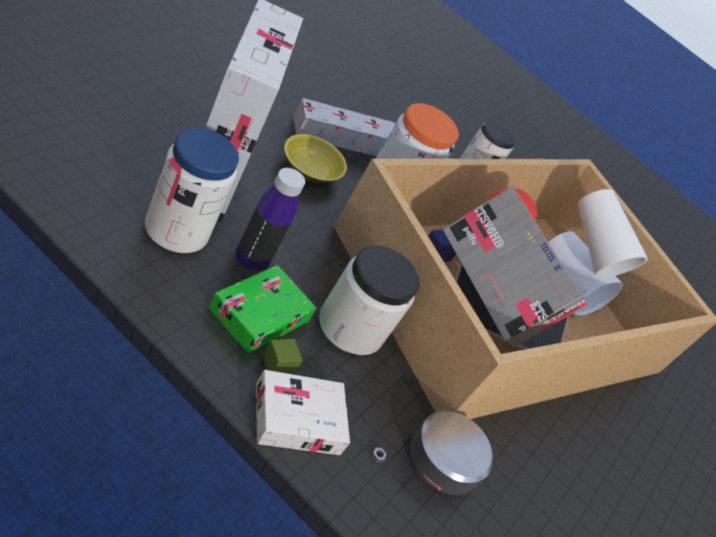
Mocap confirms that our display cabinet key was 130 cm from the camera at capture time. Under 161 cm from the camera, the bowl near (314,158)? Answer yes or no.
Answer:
Yes
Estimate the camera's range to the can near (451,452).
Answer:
Roughly 84.2 cm
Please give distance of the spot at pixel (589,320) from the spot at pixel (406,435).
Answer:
Roughly 39.8 cm
